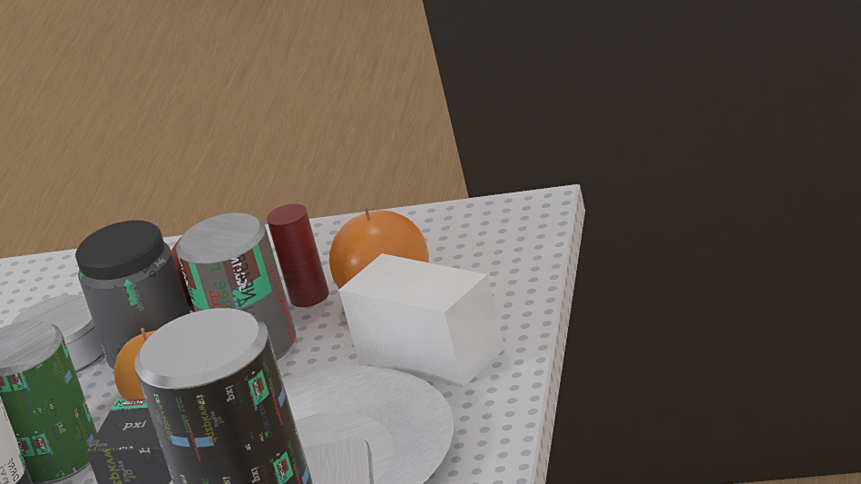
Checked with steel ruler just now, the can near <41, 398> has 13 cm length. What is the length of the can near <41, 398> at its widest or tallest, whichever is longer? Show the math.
Real size = 13.0 cm (your figure)
So the length is 13.0 cm.
